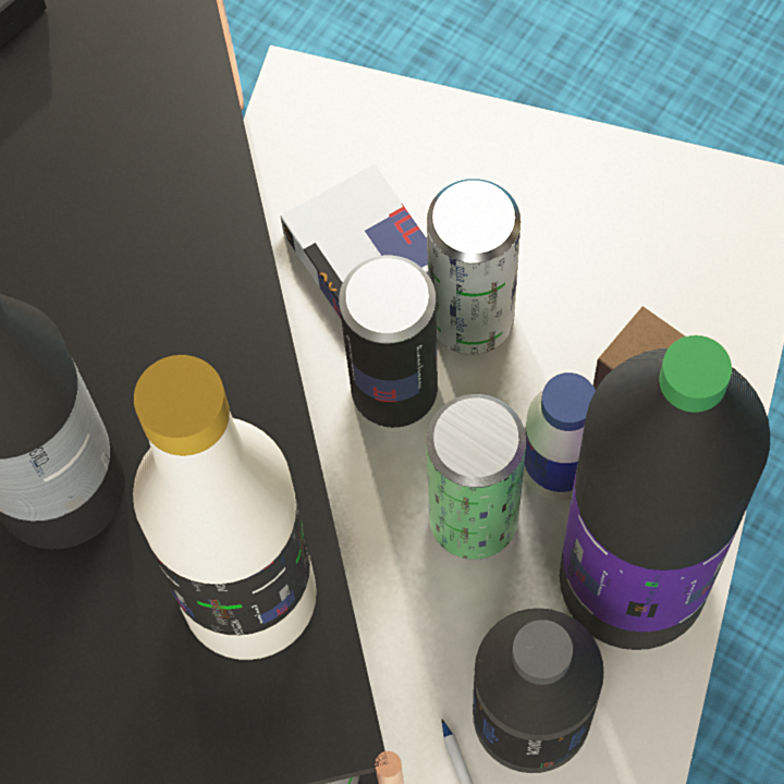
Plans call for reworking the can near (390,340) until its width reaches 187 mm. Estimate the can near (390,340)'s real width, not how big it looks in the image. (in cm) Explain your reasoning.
Depth ≈ 103.8 cm
Opposite edges: (344, 344), (436, 339)
Size in the image = √((436 − 344)² + (344 − 339)²) = 92 px
Focal length ≈ 1870 px
Physical size = depth × size in the image / focal length = 103.8 × 92 / 1870 = 5.1 cm
